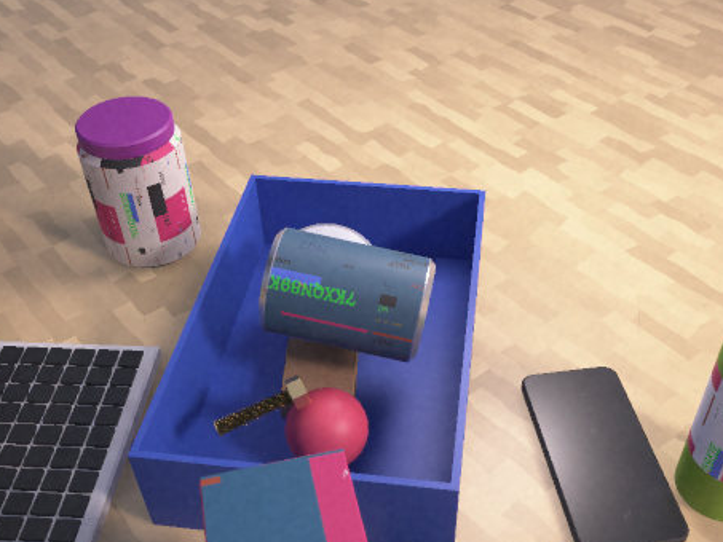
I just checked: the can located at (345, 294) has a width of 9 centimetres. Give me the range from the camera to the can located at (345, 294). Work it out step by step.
True size = 9.0 cm (from the question)
Edge pixels: (333, 346), (356, 243)
Apparent size = sqrt((356 - 333)^2 + (346 - 243)^2) = 106 px
Focal length: about 850 px
Distance from the camera = focal length * true size / apparent size = 850 * 9.0 / 106 = 72.2 cm
